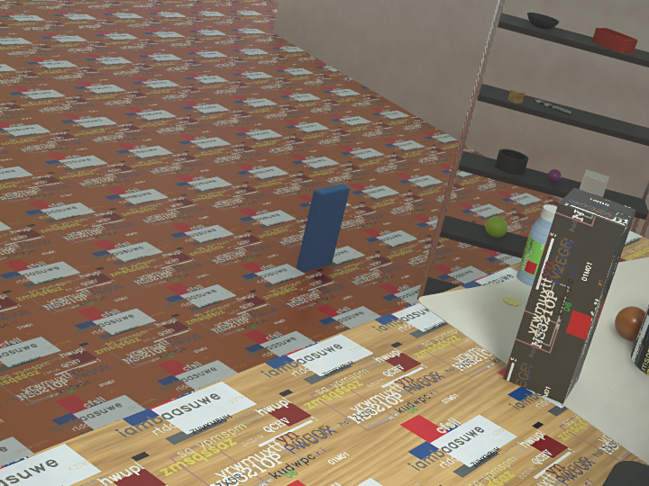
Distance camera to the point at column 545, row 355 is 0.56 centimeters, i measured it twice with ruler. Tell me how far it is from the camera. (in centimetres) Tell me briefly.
0.56 centimeters can't be right. It looks like about 118.2 centimeters.

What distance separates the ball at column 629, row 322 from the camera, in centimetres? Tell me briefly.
Roughly 134.9 centimeters.

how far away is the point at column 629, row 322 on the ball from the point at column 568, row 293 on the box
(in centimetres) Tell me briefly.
I'd say 23.4 centimeters.

